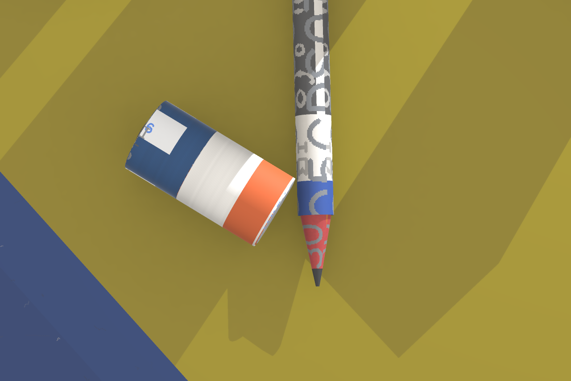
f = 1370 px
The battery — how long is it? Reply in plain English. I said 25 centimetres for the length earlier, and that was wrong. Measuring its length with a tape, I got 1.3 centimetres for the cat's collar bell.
The span of the battery along its longest direction is 5 centimetres.

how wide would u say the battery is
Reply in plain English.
The physical width of the battery comes out to 2.5 centimetres.

